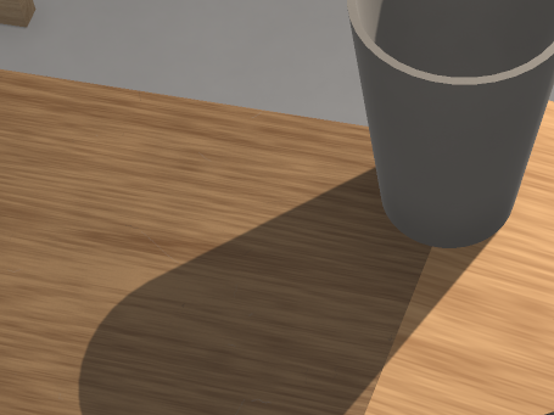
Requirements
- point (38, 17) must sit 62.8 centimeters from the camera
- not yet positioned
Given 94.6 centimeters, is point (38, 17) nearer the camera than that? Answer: No.
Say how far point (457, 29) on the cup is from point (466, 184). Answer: About 6.5 centimeters.
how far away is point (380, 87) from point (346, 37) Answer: About 128.7 centimeters.
